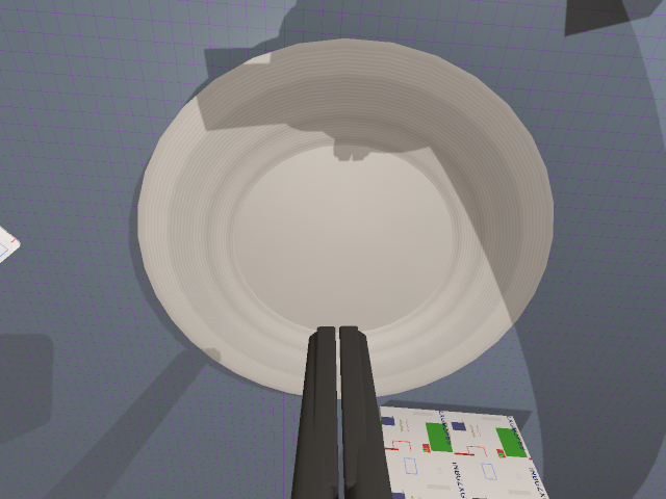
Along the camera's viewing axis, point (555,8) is 0.161 metres out.
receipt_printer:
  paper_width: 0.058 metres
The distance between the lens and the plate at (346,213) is 0.206 metres.
